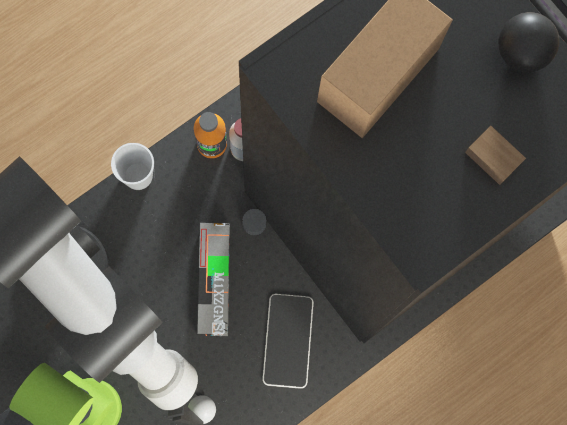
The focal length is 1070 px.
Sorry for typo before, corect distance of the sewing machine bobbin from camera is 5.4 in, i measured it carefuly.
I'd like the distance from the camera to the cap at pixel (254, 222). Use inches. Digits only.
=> 71.2
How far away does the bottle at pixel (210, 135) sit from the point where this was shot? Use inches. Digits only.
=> 69
